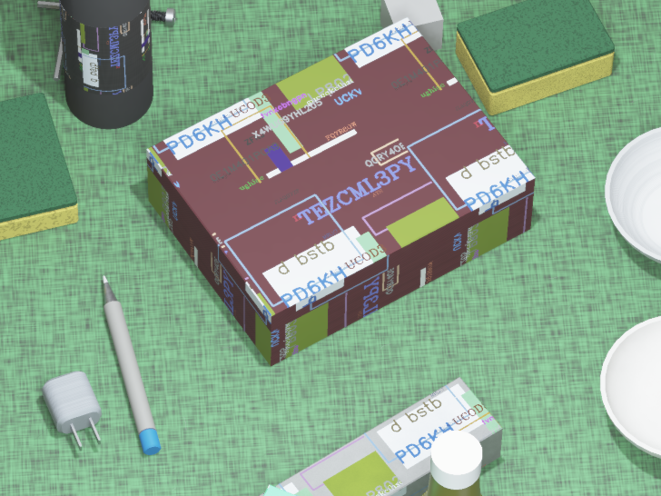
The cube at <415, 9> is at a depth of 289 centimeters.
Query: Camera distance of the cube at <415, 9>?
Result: 289 centimeters.
